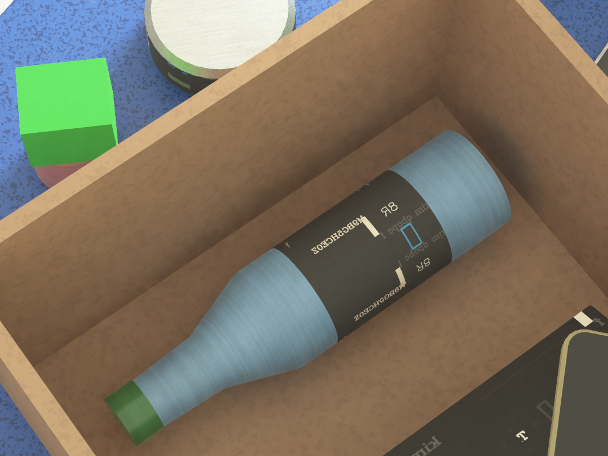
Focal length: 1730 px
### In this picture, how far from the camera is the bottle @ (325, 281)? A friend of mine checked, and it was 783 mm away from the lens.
783 mm.

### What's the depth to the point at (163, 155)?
Around 719 mm.

